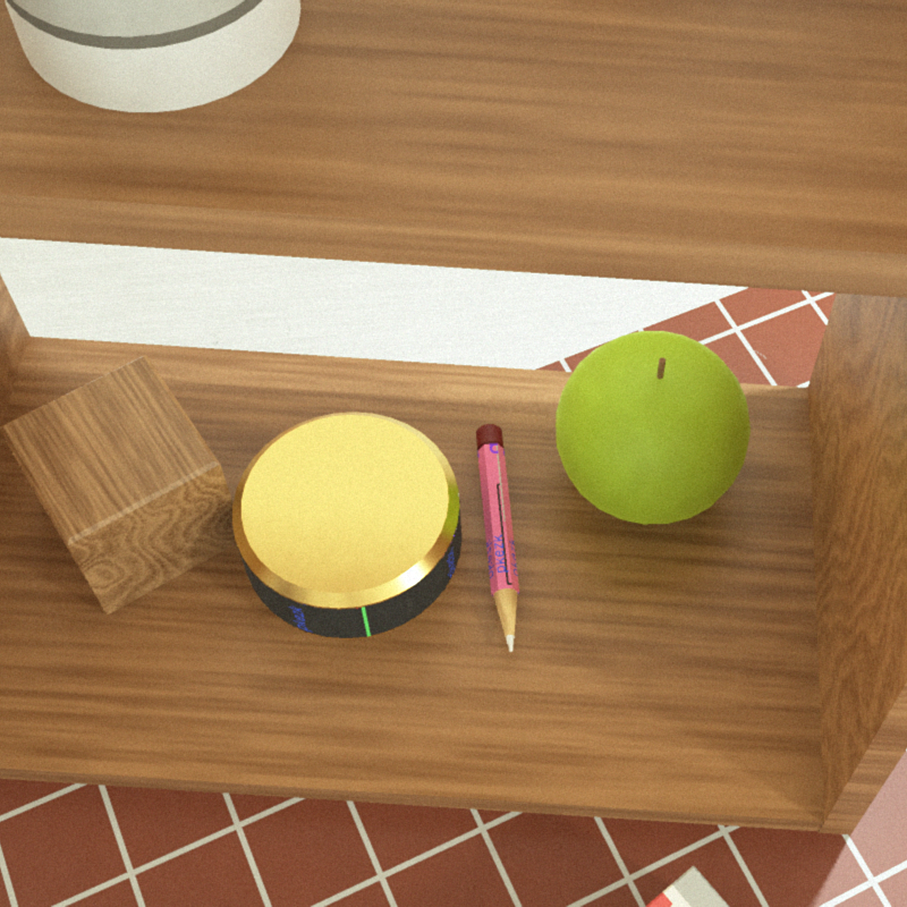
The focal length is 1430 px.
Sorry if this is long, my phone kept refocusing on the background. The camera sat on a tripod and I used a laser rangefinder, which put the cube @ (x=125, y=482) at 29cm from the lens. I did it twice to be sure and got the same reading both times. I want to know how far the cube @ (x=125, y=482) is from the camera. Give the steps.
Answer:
Depth = 29.0 cm (from the question)
No estimate is needed, so the answer is 29.0 cm.
